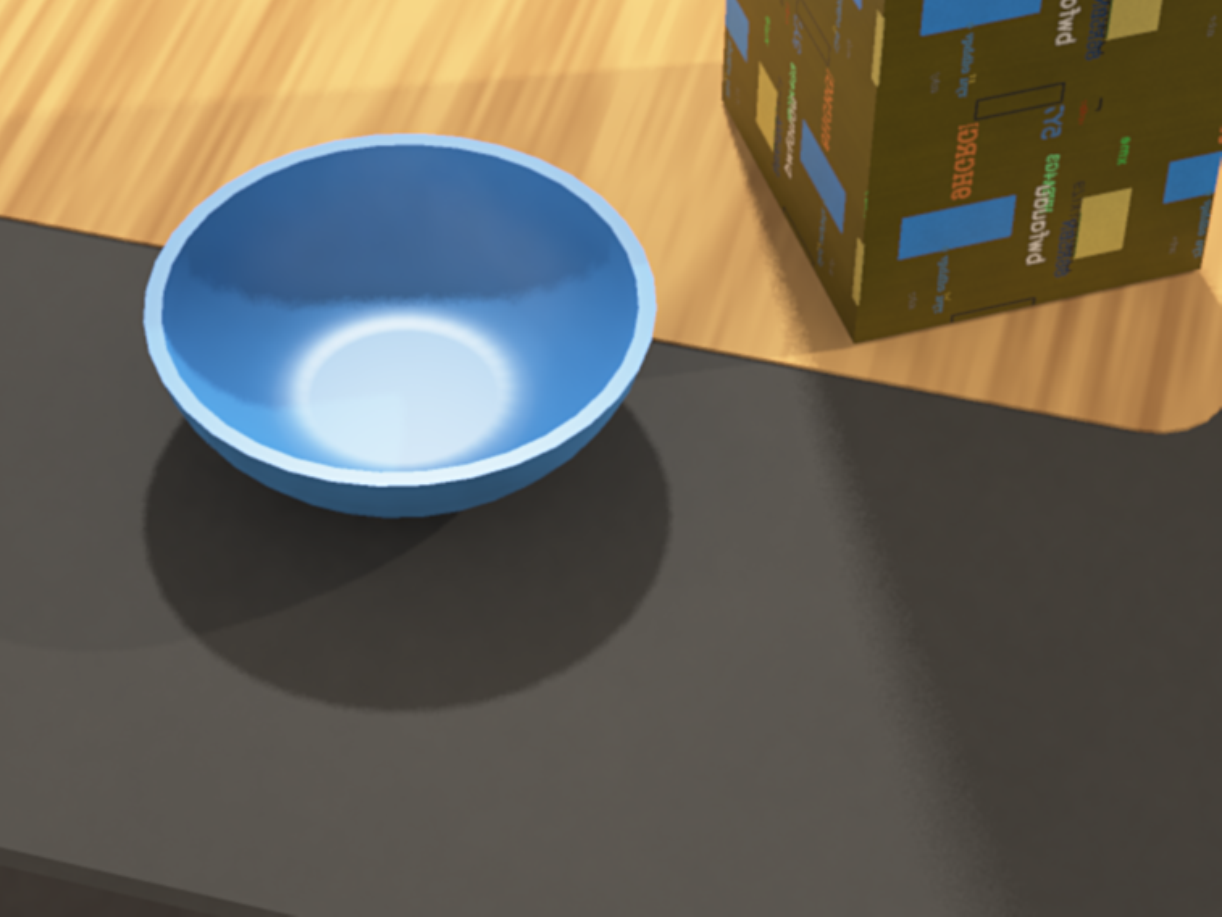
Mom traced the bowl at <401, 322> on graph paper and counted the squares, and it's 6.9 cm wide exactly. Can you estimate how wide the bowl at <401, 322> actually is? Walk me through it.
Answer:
Actual size = 6.9 cm (from the question)
So the width is 6.9 cm.
